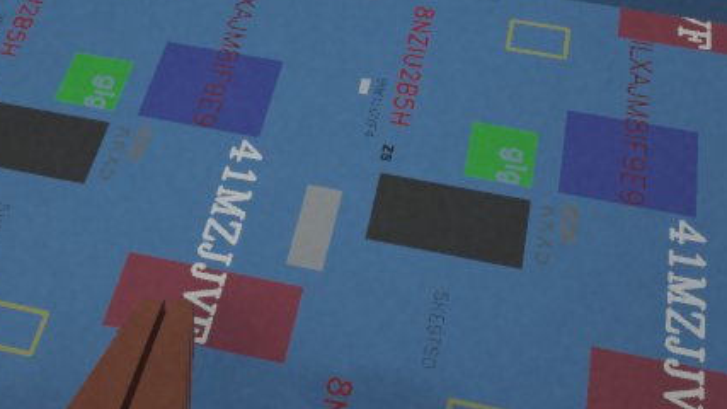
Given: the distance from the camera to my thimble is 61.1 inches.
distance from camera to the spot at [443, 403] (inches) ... 4.6
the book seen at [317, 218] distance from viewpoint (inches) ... 5.1
